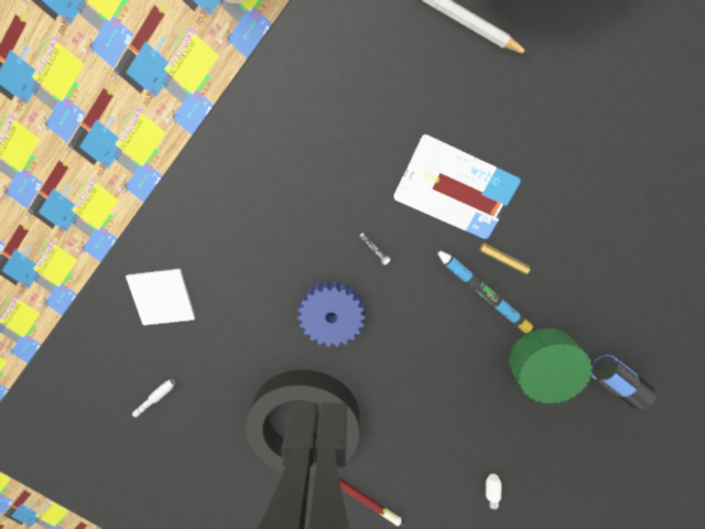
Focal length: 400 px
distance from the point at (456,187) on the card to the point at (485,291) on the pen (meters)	0.091
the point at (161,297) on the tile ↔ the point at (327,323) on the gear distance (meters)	0.15
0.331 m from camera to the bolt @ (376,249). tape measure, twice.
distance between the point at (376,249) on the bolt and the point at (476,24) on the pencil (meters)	0.175
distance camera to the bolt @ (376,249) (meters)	0.331
